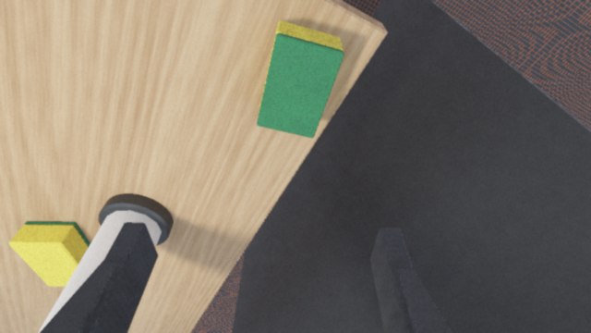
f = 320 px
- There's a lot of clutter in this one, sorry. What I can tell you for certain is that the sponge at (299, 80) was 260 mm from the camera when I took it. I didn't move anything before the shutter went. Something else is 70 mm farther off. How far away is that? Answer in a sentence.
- It works out to 330 mm.
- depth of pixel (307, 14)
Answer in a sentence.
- The depth is 262 mm.
